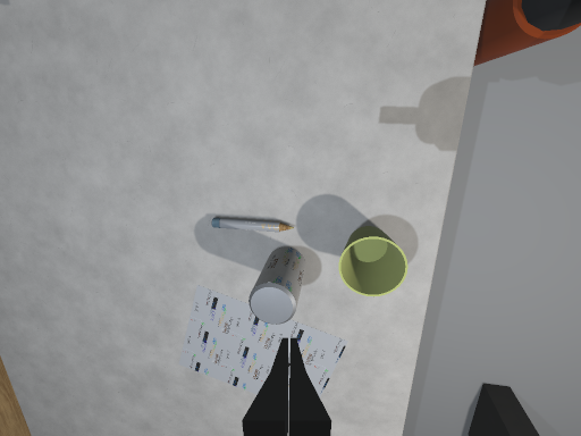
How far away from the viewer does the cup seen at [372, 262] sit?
487 mm

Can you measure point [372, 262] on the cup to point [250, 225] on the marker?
206 mm

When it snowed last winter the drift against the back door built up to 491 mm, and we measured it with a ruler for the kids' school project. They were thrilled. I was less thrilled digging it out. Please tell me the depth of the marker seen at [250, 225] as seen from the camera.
489 mm

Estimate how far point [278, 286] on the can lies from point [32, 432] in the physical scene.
932 mm

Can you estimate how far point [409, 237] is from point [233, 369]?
438 mm

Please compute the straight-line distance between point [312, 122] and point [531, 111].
1021 mm

